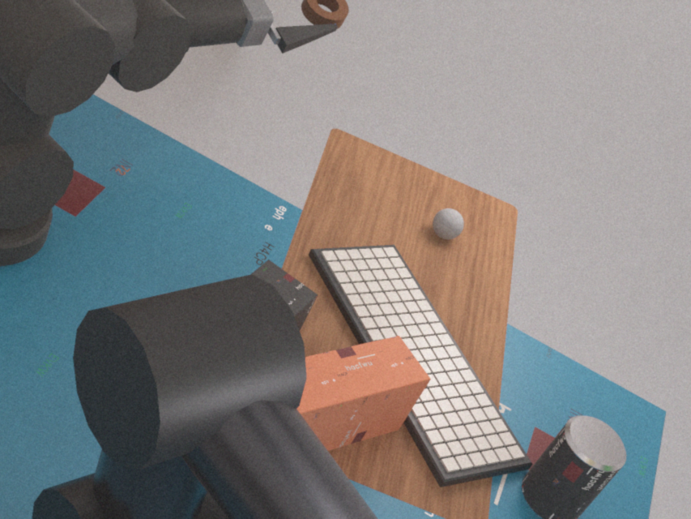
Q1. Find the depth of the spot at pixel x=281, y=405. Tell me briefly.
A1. Roughly 788 millimeters from the viewpoint.

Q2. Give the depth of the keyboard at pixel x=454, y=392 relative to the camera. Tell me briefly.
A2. It's roughly 1355 millimeters from the lens.

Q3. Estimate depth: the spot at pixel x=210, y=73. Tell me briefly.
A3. 2871 millimeters or so.

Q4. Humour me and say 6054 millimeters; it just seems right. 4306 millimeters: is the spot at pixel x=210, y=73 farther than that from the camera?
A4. Nope

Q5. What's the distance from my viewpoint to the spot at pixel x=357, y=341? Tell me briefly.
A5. It's 1377 millimeters away.

